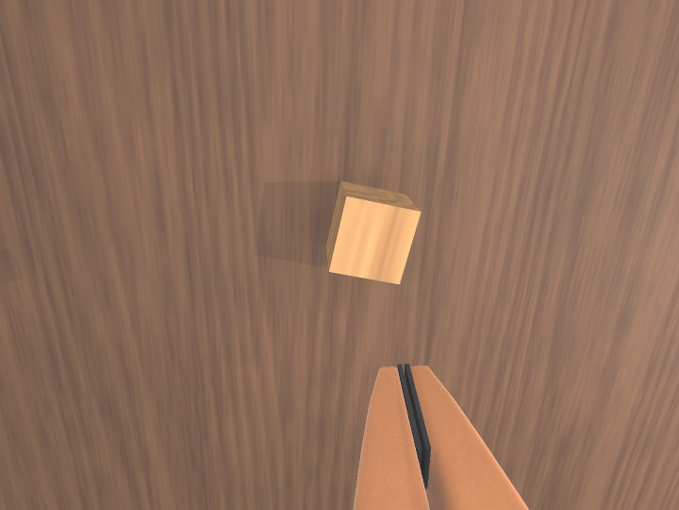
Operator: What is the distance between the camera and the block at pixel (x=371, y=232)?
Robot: 186 millimeters
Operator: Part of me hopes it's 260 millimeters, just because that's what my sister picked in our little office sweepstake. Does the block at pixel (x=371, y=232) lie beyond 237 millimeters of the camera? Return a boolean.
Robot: false
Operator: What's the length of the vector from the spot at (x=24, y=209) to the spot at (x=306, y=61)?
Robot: 146 millimeters
